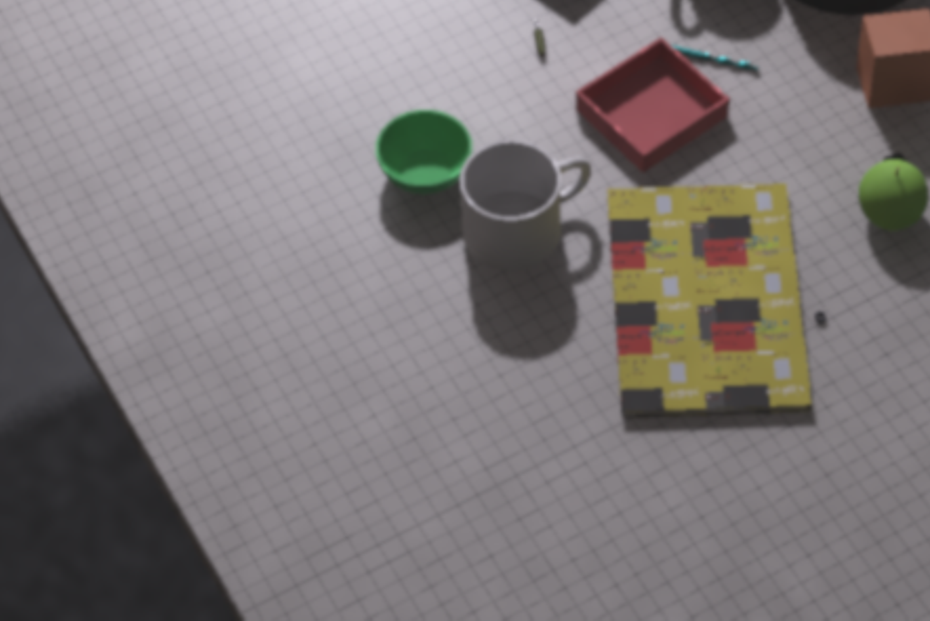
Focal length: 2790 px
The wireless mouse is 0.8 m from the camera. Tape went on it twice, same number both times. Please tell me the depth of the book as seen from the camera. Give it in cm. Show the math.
Physical span ≈ 16.3 cm
Edges: (616, 306), (799, 294)
Span in the image = sqrt((799 - 616)^2 + (306 - 294)^2) = 183 px
Depth = focal length * physical span / span in the image = 2790 * 16.3 / 183 = 248.5 cm
